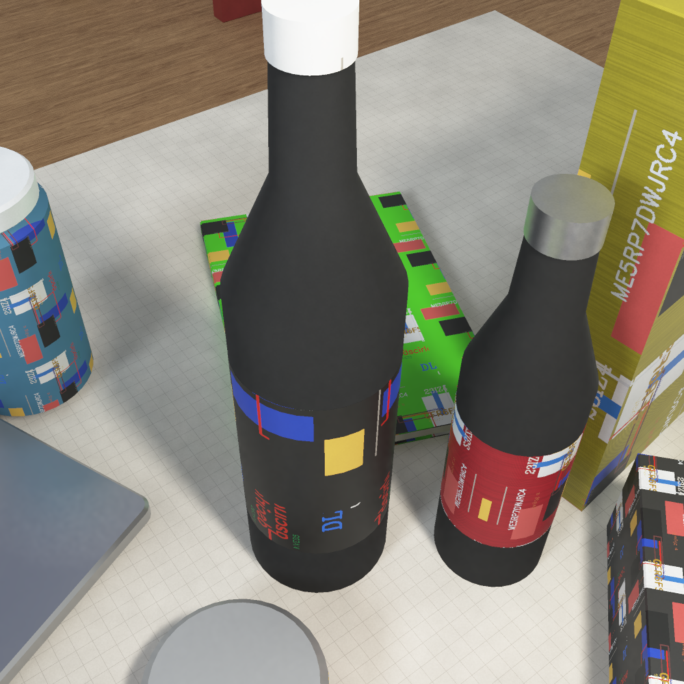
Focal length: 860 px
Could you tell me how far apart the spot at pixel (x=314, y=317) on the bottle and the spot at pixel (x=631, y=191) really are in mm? 146 millimeters.
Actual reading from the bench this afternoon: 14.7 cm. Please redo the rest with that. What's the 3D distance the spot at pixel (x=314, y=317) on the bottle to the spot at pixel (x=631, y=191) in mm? 147 millimeters.
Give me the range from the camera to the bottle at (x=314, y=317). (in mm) 317 millimeters.
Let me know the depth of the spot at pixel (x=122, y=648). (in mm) 433 millimeters.
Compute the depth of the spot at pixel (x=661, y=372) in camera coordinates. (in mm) 445 millimeters.
